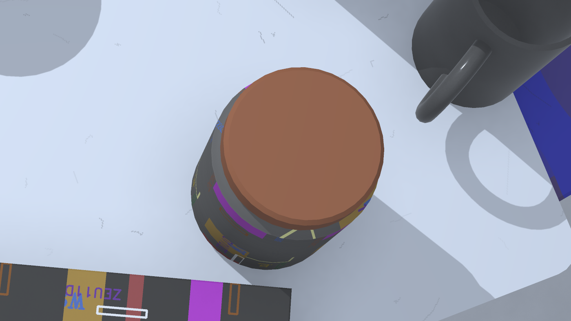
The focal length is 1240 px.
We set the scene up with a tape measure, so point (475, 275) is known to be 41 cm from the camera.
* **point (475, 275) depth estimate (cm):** 41
